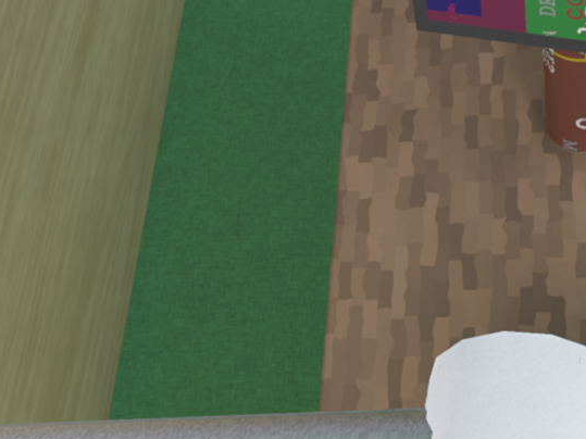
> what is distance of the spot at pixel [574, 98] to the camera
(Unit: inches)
38.9 in
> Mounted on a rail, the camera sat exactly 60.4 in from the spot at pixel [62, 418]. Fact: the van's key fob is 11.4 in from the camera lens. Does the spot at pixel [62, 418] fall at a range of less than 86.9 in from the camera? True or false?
true
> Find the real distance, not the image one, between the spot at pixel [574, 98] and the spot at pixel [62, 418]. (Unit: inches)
29.6 in
